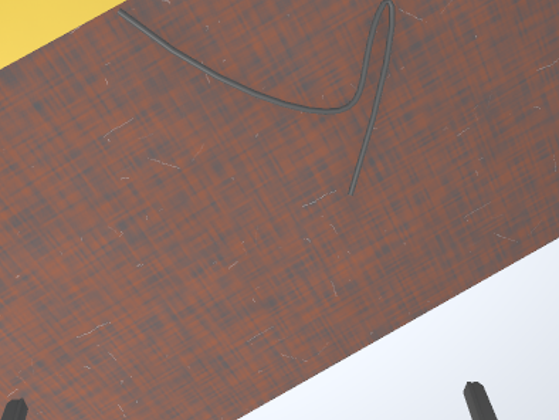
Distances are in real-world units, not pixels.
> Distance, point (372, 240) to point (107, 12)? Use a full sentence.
The vector from point (372, 240) to point (107, 12) has a length of 296 mm.
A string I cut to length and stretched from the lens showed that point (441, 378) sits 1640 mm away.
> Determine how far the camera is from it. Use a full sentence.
Seen from the camera, point (441, 378) lies at a depth of 1640 mm.
